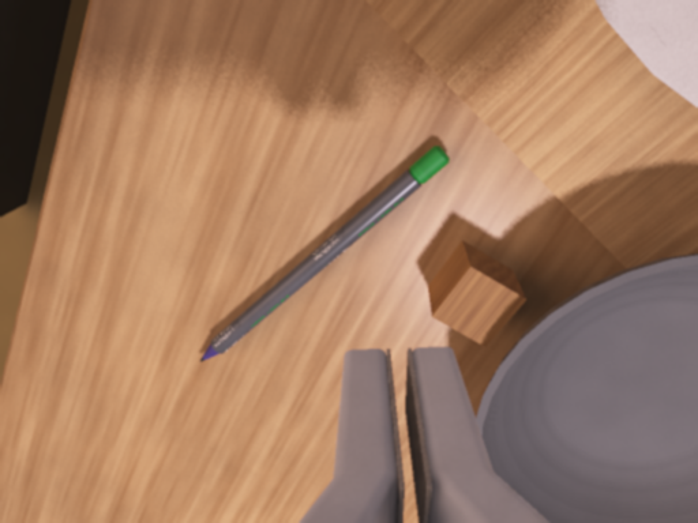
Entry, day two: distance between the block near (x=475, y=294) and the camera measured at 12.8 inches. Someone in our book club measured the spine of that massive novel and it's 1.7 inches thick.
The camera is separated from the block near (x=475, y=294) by 12.8 inches.
